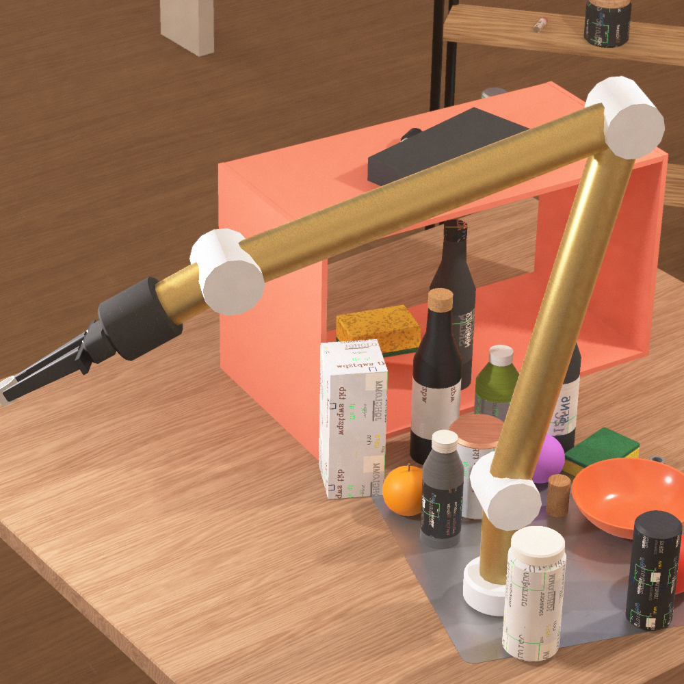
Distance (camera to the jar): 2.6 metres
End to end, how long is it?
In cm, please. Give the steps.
Distance from the camera = 260.0 cm (as stated)
Edge pixels: (530, 661), (539, 526)
Size in pixels = √((539 - 530)² + (661 - 526)²) = 135 px
Focal length ≈ 2340 px
Actual size = distance from the camera × size in pixels / focal length = 260.0 × 135 / 2340 = 15.0 cm
